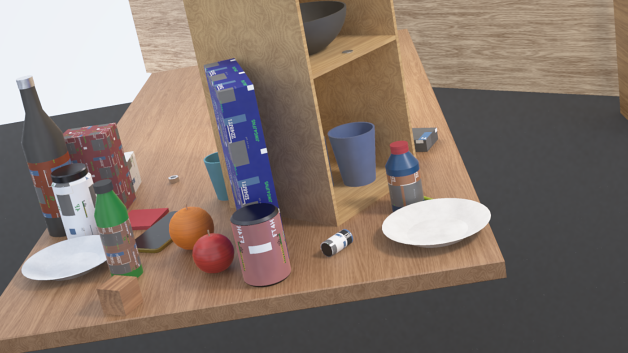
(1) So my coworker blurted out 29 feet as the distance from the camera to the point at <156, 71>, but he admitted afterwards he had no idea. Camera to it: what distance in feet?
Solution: Approximately 23 feet
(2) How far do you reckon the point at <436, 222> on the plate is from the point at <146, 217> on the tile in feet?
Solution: Approximately 1.8 feet
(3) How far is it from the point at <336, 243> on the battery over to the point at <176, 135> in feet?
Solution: Approximately 2.9 feet
